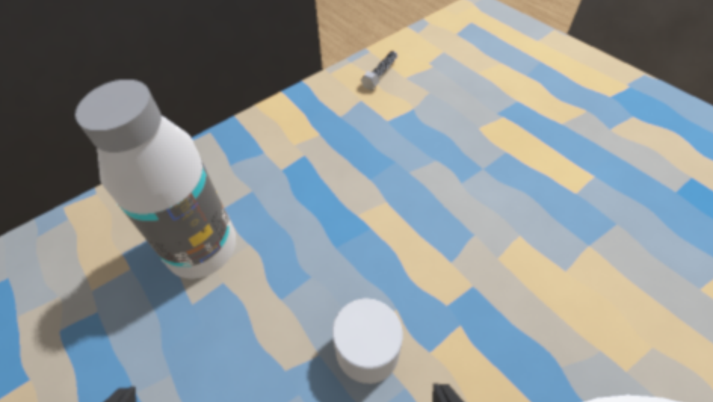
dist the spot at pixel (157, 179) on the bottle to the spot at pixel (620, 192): 260 mm
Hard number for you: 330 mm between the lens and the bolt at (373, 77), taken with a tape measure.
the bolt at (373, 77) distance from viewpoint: 330 mm
